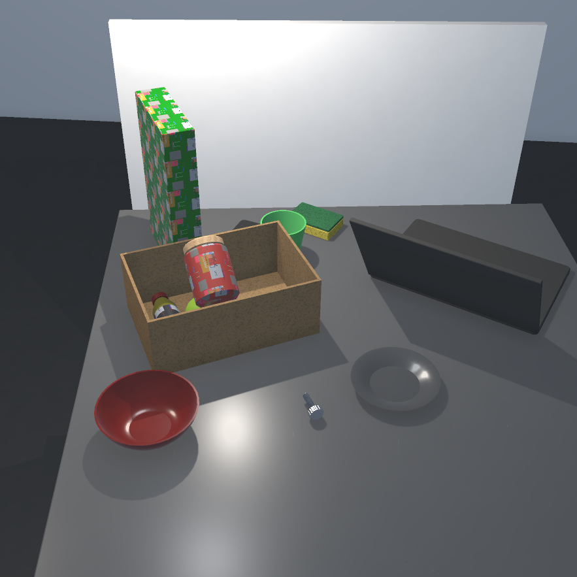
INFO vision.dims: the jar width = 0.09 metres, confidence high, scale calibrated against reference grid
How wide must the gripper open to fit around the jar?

0.09 metres

